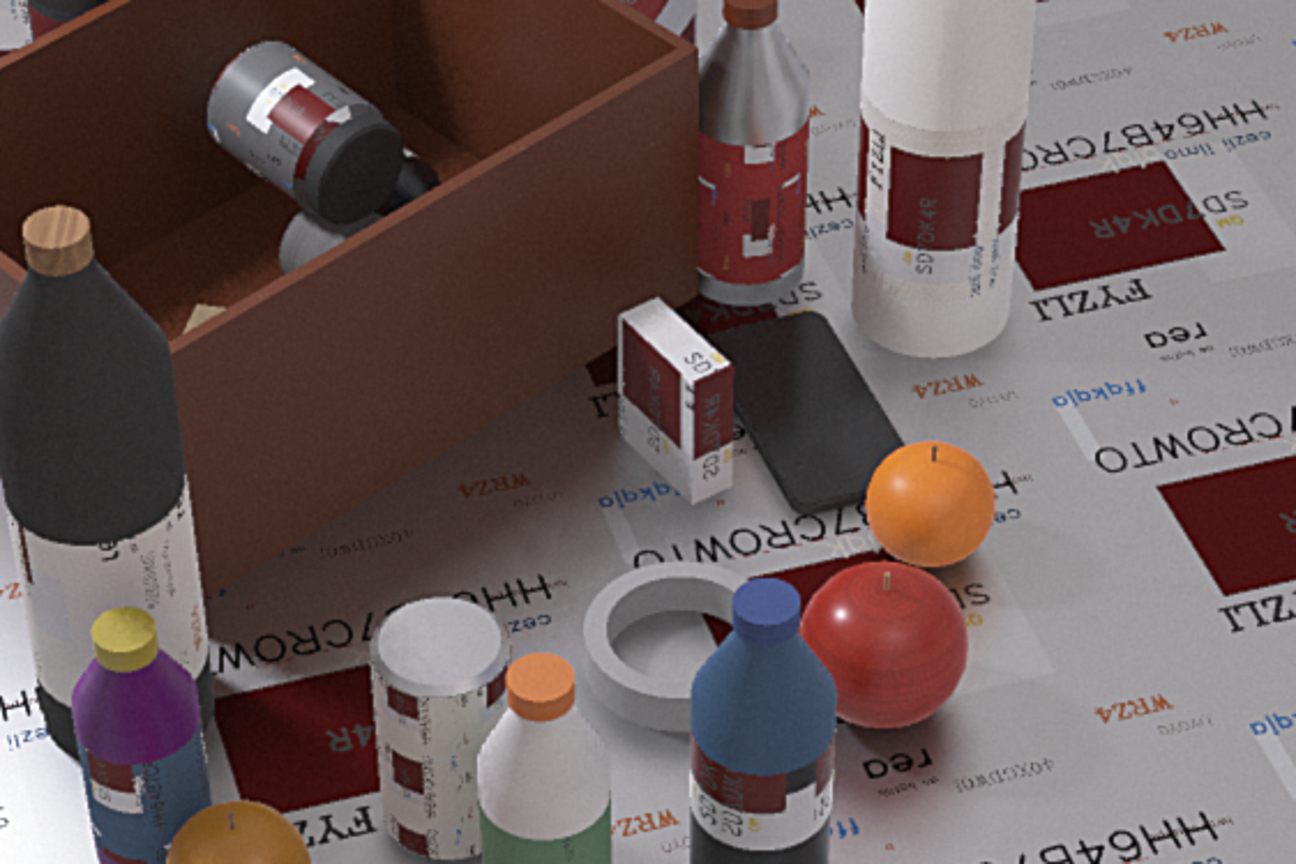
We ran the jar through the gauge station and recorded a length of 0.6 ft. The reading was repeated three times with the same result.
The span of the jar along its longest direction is 0.6 ft.
